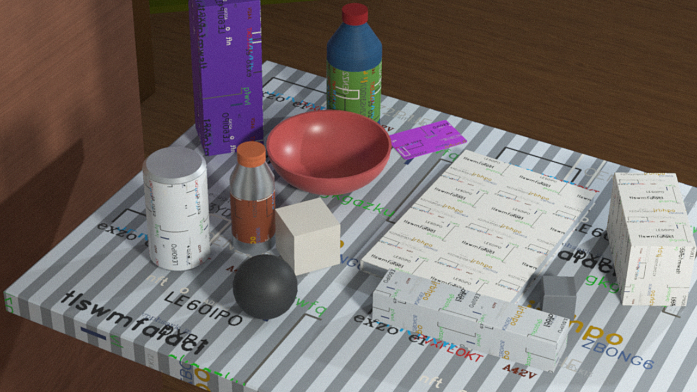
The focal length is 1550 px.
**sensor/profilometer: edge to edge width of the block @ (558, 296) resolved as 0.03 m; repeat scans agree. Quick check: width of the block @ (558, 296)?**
0.03 m

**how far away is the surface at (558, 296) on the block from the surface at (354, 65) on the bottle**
About 0.32 m

